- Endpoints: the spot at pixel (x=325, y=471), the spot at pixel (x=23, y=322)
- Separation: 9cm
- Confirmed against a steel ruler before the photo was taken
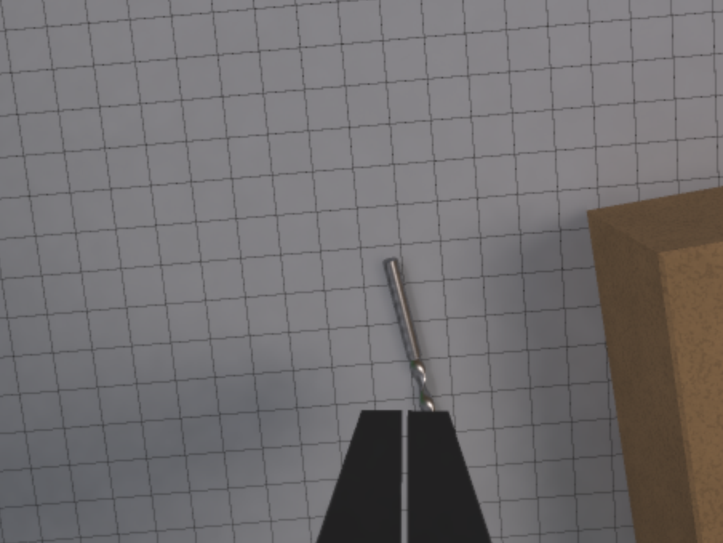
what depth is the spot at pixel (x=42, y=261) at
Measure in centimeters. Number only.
24.8
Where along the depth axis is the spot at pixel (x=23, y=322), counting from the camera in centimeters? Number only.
25.1
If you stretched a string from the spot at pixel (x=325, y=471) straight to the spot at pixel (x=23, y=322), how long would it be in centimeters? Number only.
9
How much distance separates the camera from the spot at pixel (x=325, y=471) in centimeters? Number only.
25.7
